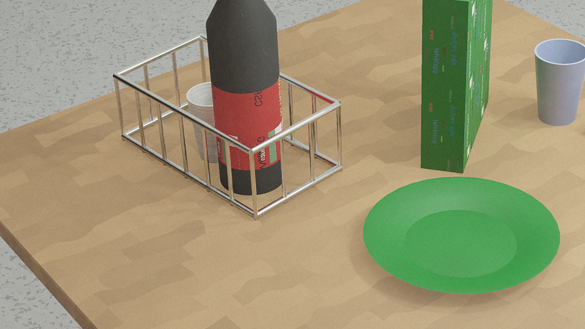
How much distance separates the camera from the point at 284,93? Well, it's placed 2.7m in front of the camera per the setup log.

The camera is 2.7m from the point at 284,93.

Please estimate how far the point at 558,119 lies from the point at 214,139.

I get 0.67m.

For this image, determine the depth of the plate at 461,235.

It's 2.26m away.

